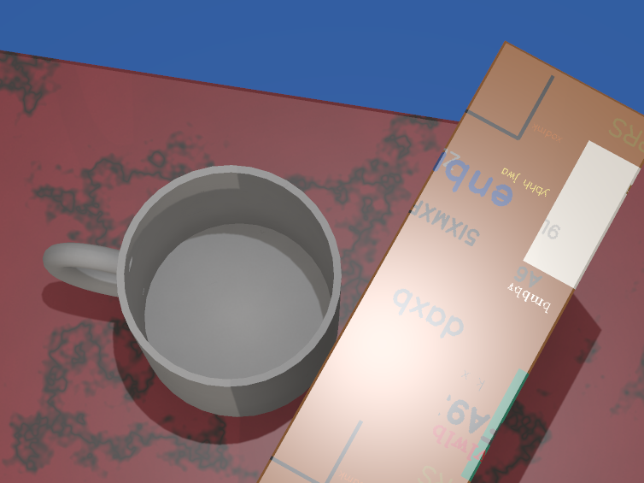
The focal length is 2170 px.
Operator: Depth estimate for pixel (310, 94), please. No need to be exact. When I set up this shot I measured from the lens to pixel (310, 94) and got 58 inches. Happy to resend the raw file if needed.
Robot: 58 inches from the camera.
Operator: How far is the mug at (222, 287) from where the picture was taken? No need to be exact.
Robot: It's 34 inches away.
